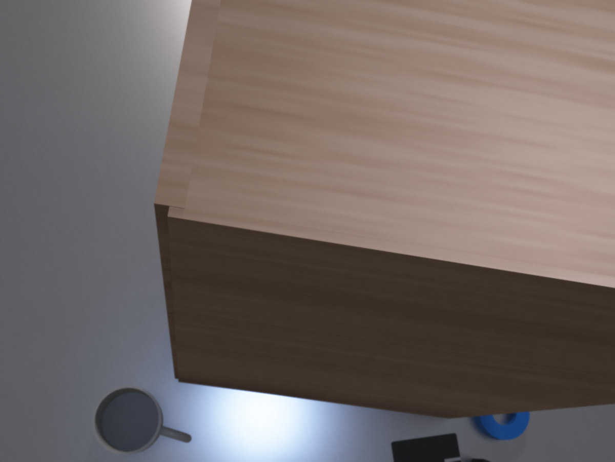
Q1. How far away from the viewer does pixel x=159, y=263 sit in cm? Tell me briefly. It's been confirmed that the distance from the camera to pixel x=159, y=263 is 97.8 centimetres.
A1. 97.8 centimetres.

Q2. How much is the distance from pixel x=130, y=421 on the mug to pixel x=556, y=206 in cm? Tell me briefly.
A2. Straight line: 74.7 centimetres.

